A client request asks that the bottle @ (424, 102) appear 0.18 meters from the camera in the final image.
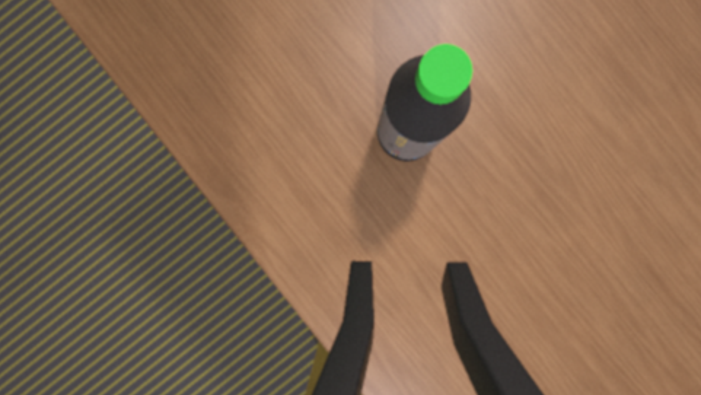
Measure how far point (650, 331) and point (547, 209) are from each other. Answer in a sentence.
The distance from point (650, 331) to point (547, 209) is 0.154 meters.
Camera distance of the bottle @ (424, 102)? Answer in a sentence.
The z-distance from the camera to the bottle @ (424, 102) is 0.233 meters.
